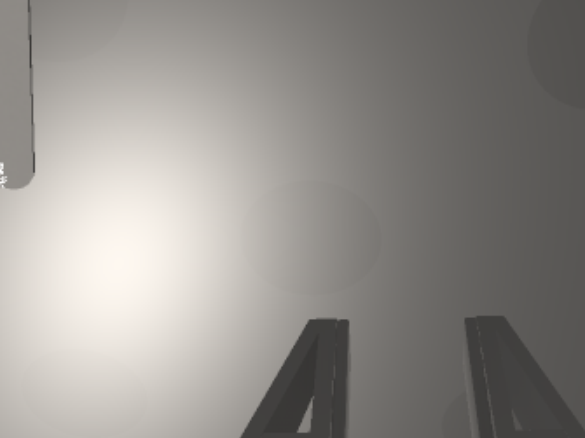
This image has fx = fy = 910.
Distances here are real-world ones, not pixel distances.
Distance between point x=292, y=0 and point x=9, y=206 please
2 inches
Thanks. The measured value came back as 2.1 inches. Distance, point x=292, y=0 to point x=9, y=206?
2.1 inches
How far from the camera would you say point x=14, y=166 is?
5.2 inches
